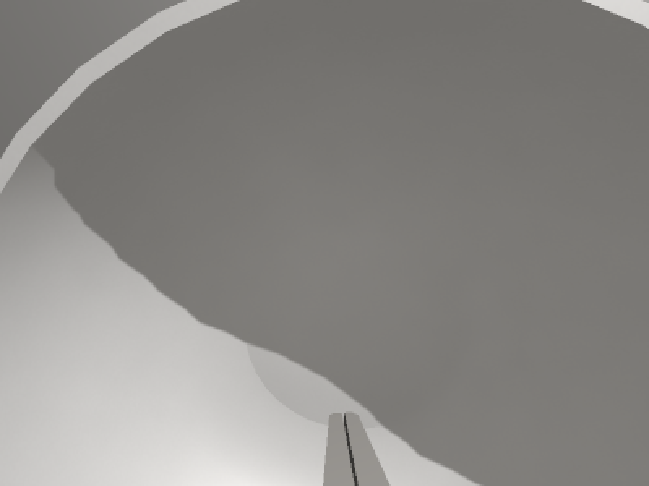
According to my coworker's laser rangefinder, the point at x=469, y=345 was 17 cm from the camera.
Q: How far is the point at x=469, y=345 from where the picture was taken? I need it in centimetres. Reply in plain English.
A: The depth is 17 cm.
